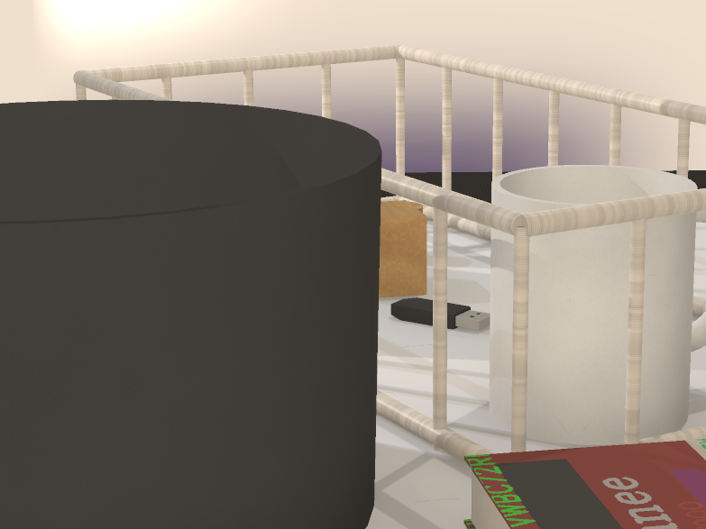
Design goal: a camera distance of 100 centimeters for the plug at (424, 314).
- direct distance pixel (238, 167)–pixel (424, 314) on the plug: 16.3 centimeters
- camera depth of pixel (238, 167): 62.2 centimeters
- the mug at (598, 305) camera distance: 60 centimeters
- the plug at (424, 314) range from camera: 75.8 centimeters
